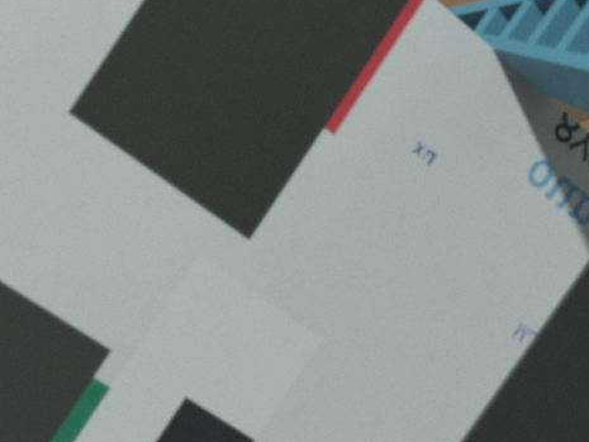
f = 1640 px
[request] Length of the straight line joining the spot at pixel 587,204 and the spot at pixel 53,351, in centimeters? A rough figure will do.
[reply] Around 8cm
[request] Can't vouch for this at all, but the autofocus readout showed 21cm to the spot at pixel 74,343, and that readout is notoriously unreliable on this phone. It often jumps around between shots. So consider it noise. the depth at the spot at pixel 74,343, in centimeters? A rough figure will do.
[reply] Around 20cm
